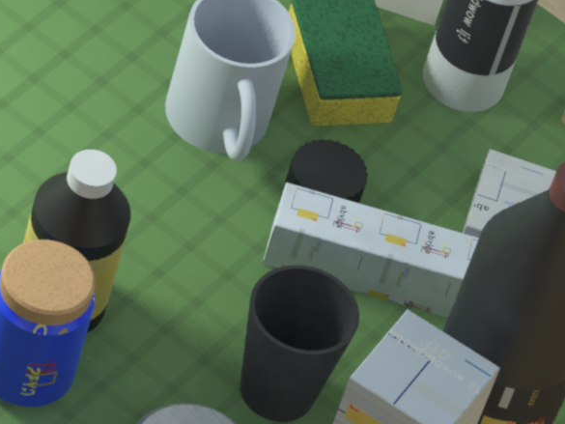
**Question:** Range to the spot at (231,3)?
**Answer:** It's about 2.76 m away.

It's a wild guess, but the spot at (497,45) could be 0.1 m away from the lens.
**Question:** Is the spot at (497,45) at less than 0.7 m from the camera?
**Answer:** no

